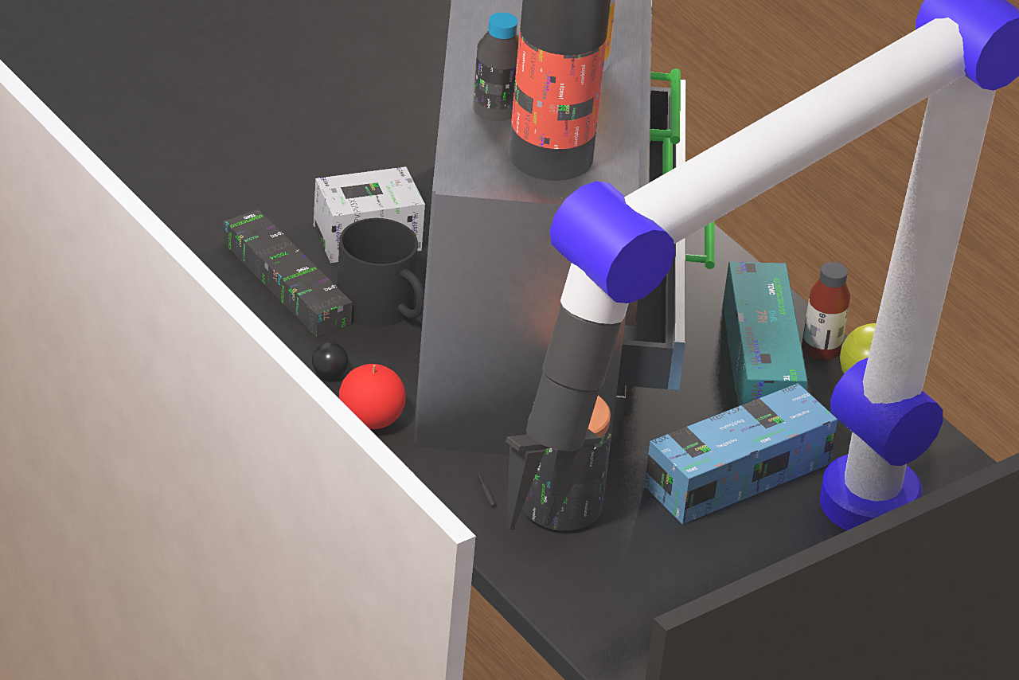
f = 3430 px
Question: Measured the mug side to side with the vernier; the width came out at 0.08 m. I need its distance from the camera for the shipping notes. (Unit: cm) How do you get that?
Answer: Actual size = 8.0 cm (your figure)
Opposite edges: (337, 277), (415, 267)
Apparent size = √((415 − 337)² + (277 − 267)²) = 79 px
Distance from the camera = focal length × actual size / apparent size = 3430 × 8.0 / 79 = 347.3 cm
